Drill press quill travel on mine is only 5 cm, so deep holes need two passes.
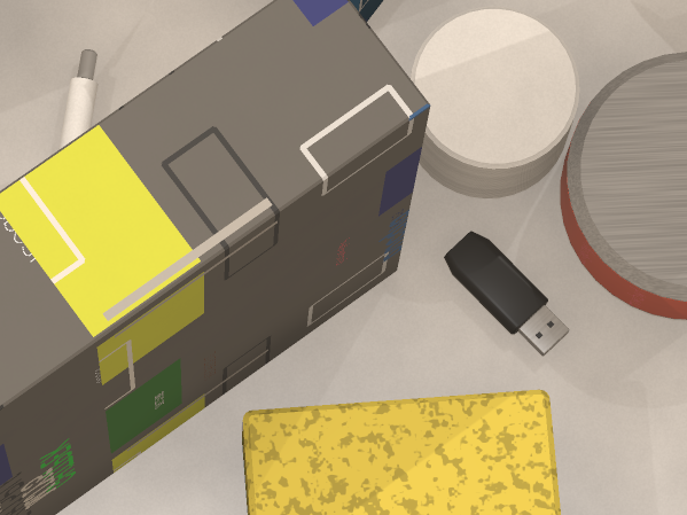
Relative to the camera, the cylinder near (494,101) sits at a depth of 125 cm.
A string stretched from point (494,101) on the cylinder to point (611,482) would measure 13 cm.
